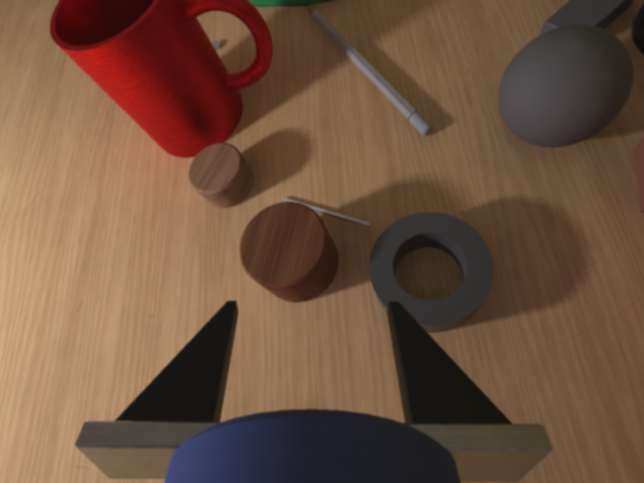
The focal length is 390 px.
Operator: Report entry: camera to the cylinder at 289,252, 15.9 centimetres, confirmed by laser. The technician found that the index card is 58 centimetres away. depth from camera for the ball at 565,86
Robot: 14.4 centimetres
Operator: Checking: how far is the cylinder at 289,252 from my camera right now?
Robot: 15.9 centimetres
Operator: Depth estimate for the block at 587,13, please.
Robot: 19 centimetres
